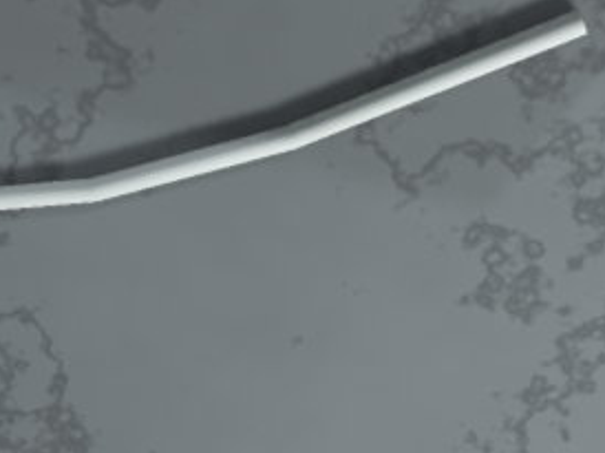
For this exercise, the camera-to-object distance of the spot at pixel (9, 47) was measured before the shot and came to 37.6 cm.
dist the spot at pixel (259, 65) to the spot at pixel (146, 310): 9.2 cm
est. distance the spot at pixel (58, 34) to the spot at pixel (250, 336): 11.5 cm
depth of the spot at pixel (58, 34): 37.4 cm
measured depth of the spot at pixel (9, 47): 37.6 cm
